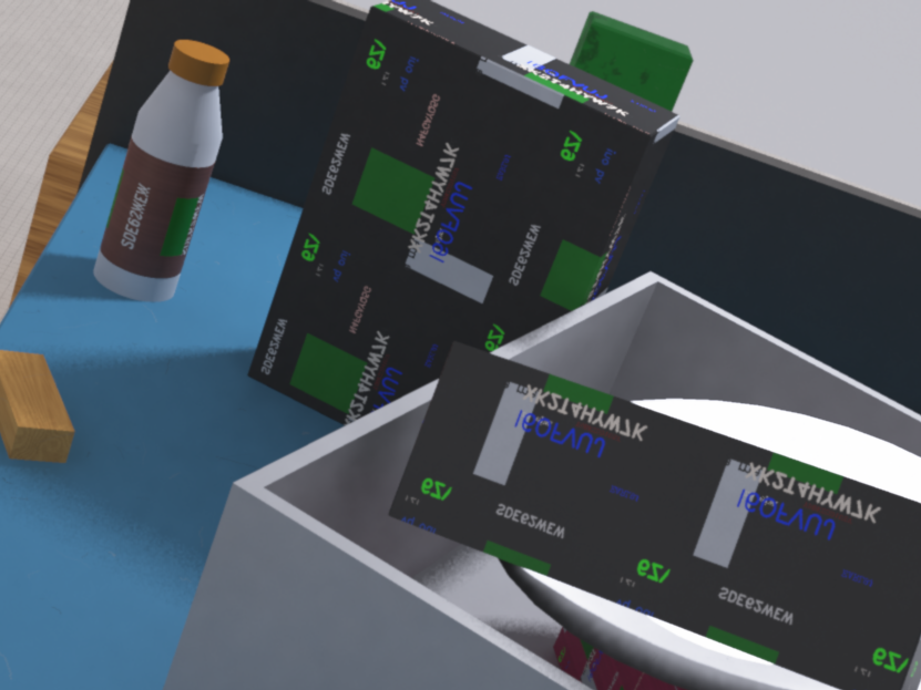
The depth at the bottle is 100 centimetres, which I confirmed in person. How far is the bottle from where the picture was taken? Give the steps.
Distance from the camera = 100.0 cm (given)
There's nothing to calculate: the depth is 100.0 cm.
